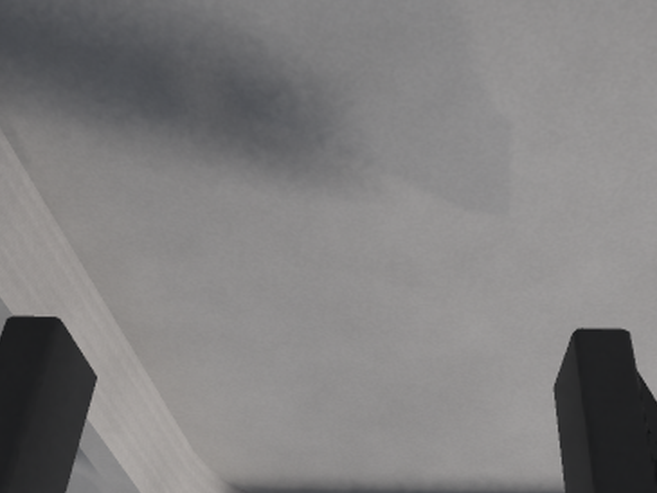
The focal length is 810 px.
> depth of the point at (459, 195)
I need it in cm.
13.8 cm
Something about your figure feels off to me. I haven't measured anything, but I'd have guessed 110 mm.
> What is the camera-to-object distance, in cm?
13.8 cm
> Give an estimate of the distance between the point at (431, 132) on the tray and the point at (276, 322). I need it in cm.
6.1 cm
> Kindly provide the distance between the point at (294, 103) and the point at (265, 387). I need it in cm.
8.1 cm
